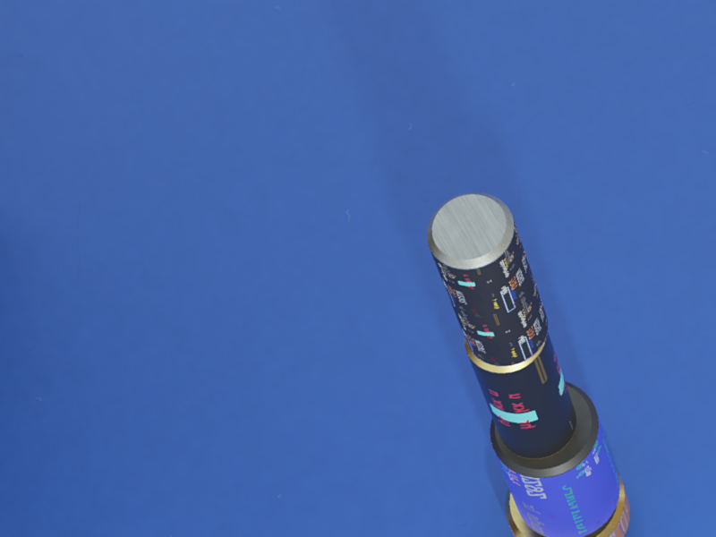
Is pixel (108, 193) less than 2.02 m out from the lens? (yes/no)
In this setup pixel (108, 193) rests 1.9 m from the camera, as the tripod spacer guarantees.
yes

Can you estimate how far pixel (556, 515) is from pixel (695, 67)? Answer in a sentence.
The Euclidean distance from pixel (695, 67) to pixel (556, 515) measures 0.35 m.

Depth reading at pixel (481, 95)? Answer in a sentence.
The distance from the camera to pixel (481, 95) is 1.88 m.

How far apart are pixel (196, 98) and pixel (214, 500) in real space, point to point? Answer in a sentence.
A string stretched from pixel (196, 98) to pixel (214, 500) would measure 0.29 m.

